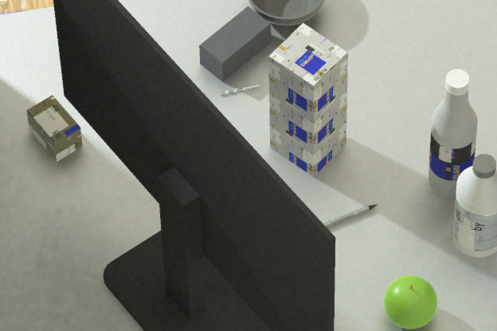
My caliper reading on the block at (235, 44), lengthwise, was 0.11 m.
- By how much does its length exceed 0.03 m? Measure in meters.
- 0.08 m.
